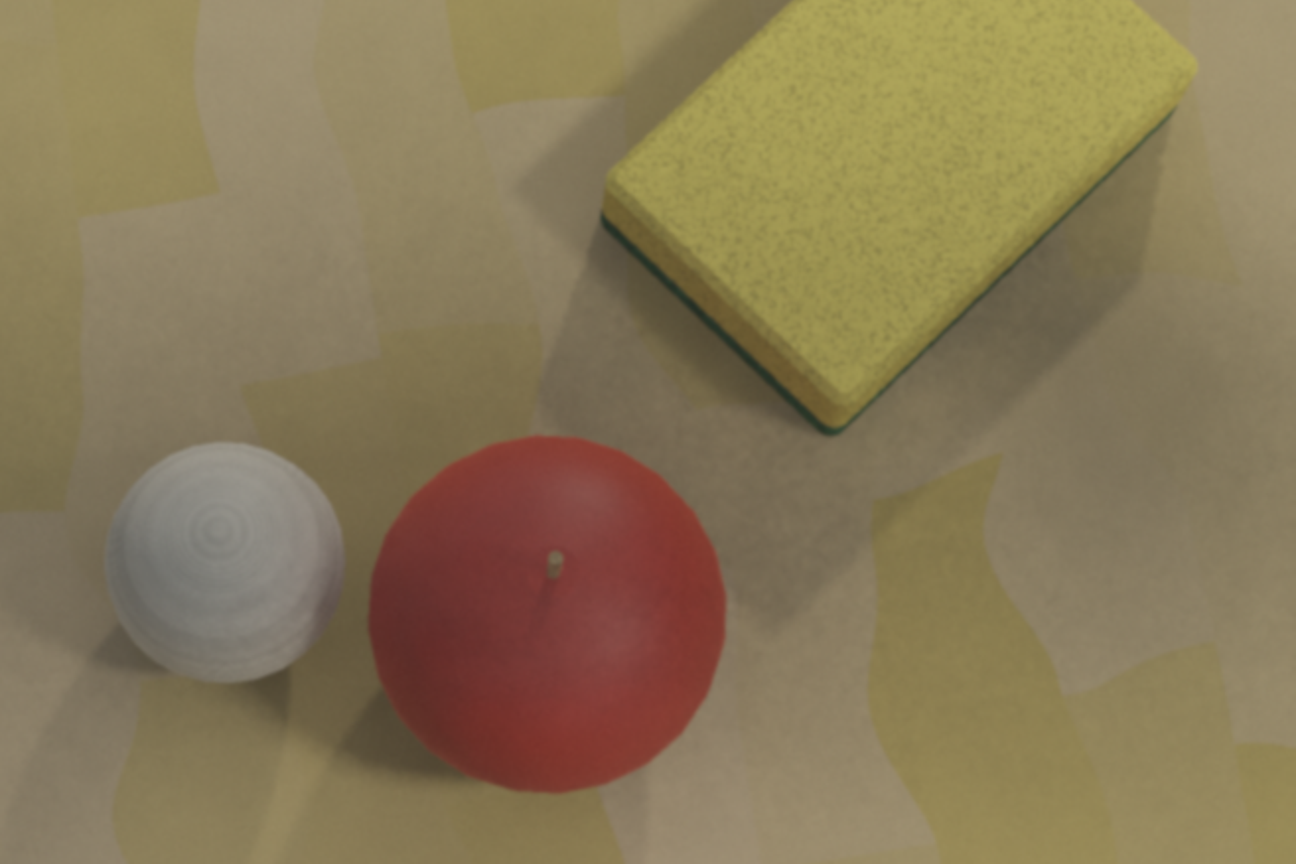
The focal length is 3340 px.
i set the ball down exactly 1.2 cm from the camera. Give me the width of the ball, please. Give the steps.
1.2 cm can't be right, so I'll go by the picture.
Distance ~ 65.3 cm
Endpoints: (140, 478), (309, 647)
Size in the image = sqrt((309 - 140)**2 + (647 - 478)**2) = 239 px
Real size = distance * size in the image / focal length = 65.3 * 239 / 3340 = 4.7 cm
